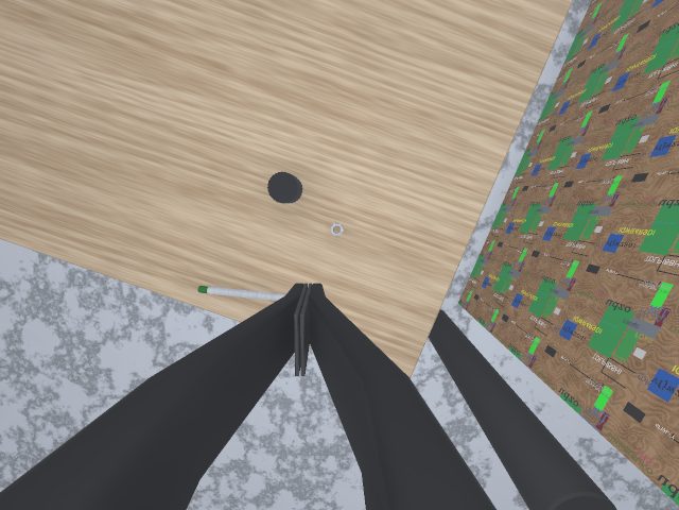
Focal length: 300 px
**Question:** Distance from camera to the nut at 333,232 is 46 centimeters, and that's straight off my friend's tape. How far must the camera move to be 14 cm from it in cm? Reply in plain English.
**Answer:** That would be 32 cm.

